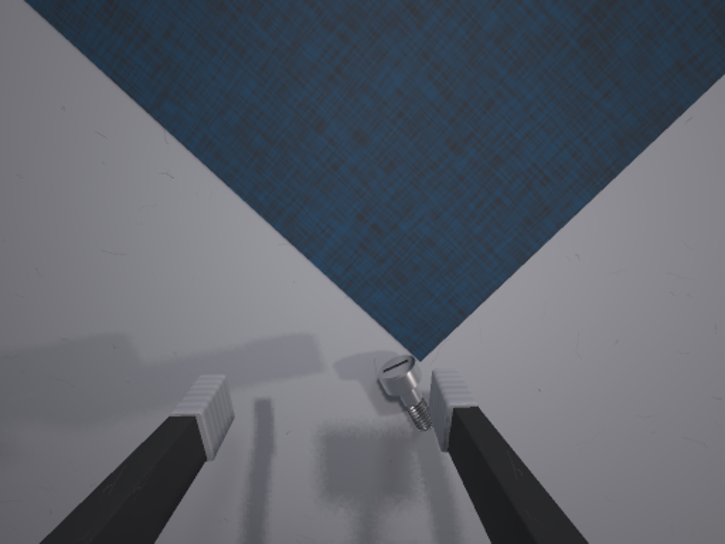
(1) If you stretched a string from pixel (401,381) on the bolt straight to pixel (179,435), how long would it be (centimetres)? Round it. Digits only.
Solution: 9
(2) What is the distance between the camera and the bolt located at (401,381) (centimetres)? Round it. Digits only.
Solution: 14
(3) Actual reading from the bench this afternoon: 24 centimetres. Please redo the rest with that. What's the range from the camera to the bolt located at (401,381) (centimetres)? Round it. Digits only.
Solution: 24
